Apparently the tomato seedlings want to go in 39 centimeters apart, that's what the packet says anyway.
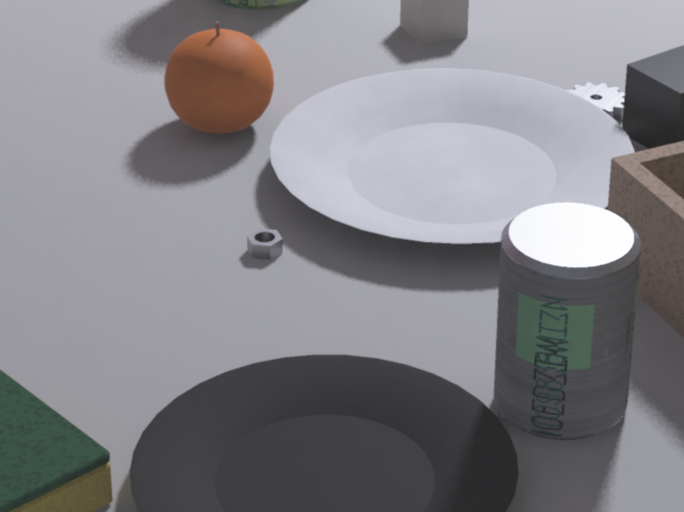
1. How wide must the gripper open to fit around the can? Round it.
7 centimeters.
